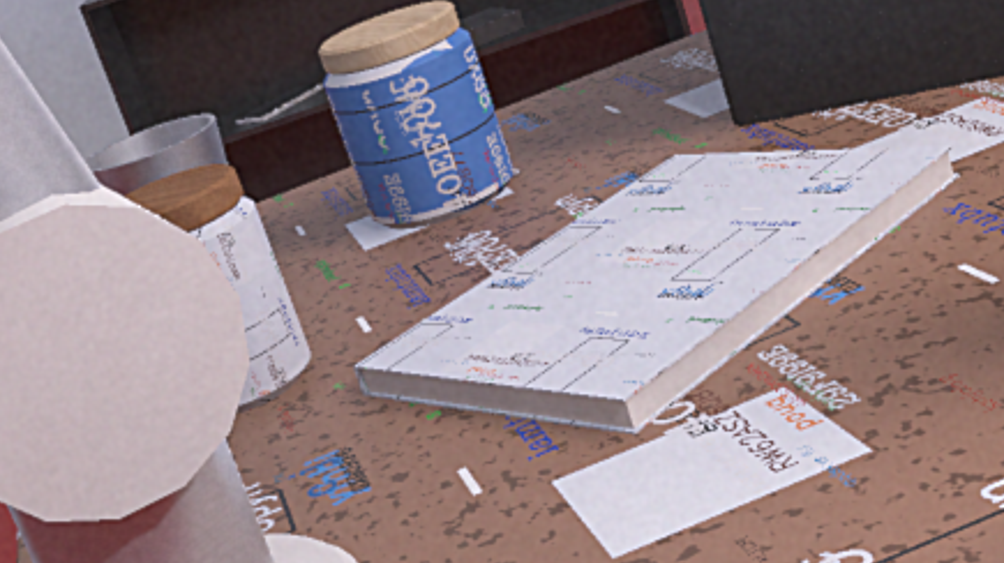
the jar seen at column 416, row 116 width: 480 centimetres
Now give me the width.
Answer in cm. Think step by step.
480 centimetres can't be right, so I'll go by the picture.
Depth ≈ 91.5 cm
Endpoints: (345, 140), (487, 93)
Apparent span = sqrt((487 - 345)^2 + (140 - 93)^2) = 150 px
Focal length ≈ 1630 px
Real span = depth * apparent span / focal length = 91.5 * 150 / 1630 = 8.4 cm
